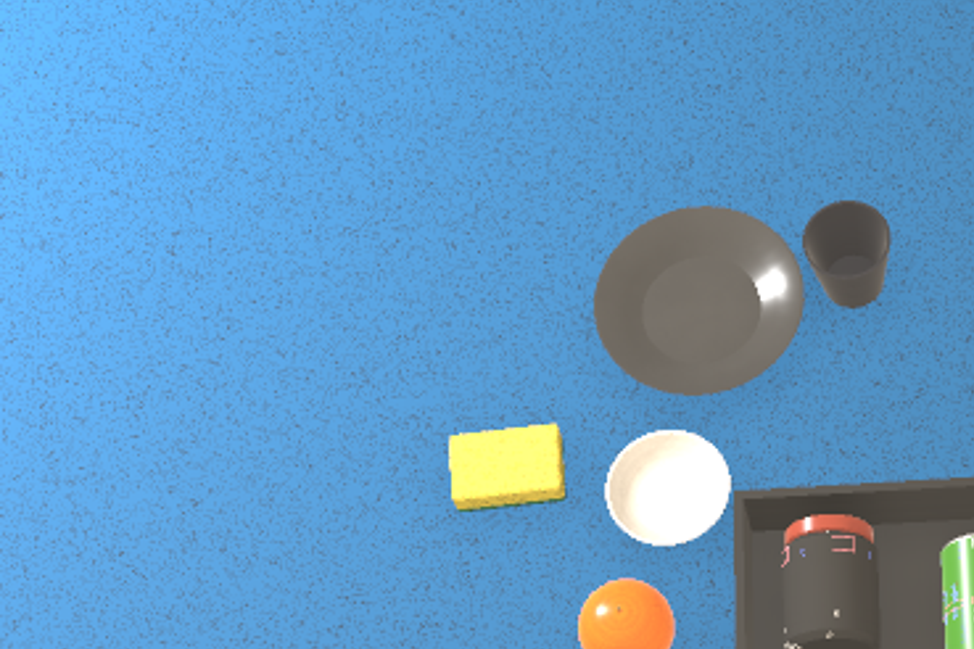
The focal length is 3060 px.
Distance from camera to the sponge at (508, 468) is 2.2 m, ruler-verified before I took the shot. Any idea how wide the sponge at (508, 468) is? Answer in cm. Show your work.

Distance from the camera ≈ 220.0 cm, as given
Opposite edges: (503, 432), (511, 505)
Span in the image = √((511 − 503)² + (505 − 432)²) = 73 px
True span = distance from the camera × span in the image ÷ focal length = 220.0 × 73 ÷ 3060 = 5.2 cm
